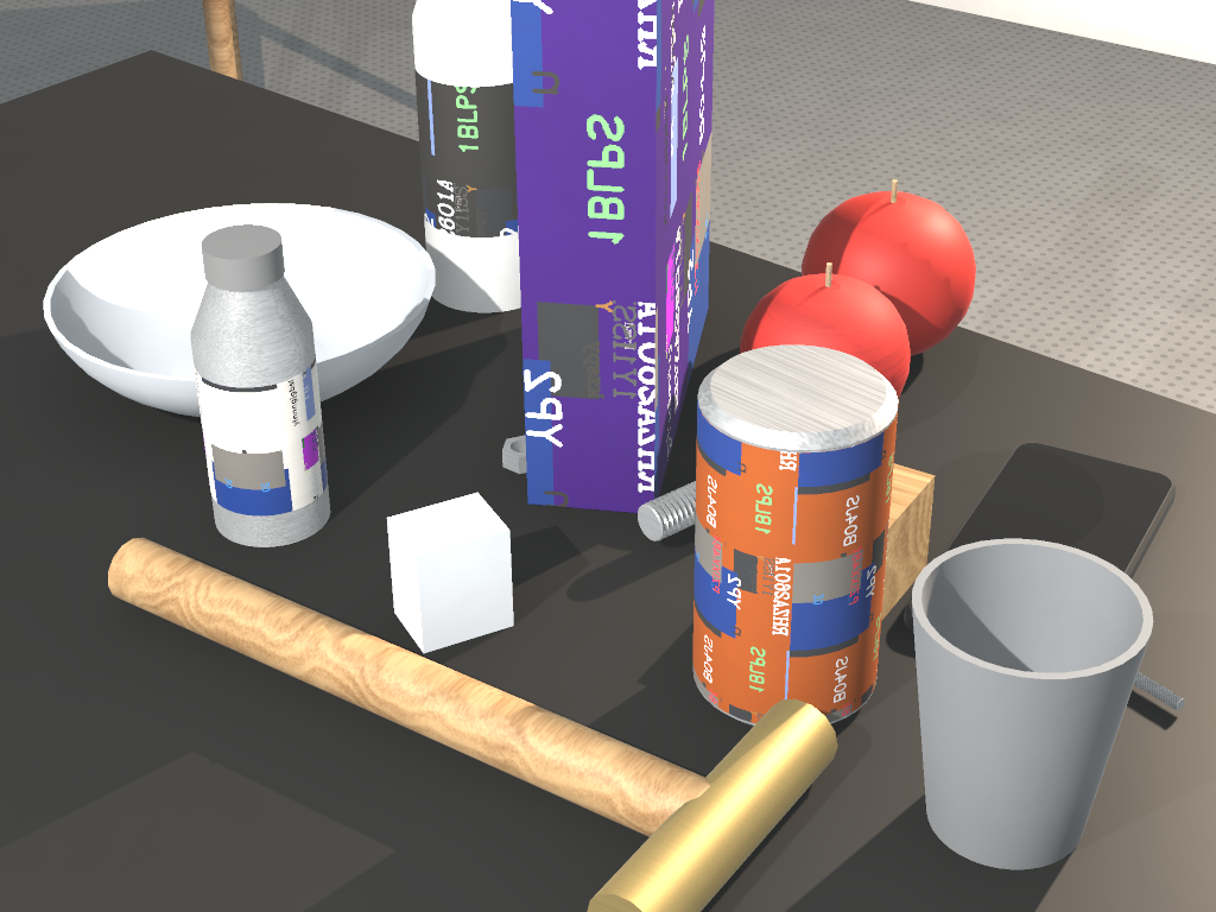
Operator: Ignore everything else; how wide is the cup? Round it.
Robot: 6 cm.
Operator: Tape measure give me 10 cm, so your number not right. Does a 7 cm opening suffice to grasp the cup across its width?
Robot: No.
